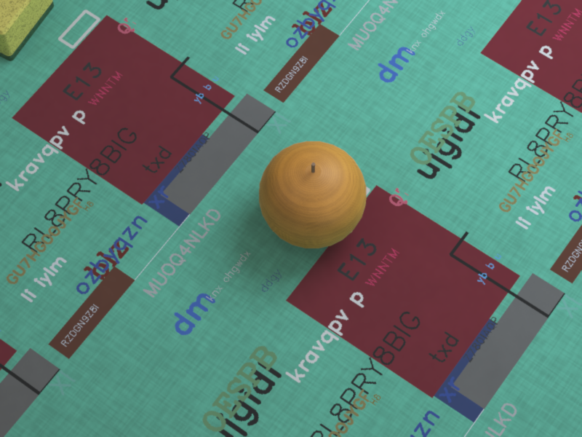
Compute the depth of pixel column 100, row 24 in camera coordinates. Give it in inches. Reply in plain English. Depth: 46.3 in.
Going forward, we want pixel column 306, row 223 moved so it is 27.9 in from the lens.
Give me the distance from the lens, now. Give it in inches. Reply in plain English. Pixel column 306, row 223 sits about 41 in away.
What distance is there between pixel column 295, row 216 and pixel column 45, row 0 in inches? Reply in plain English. Looks like 10.8 in.
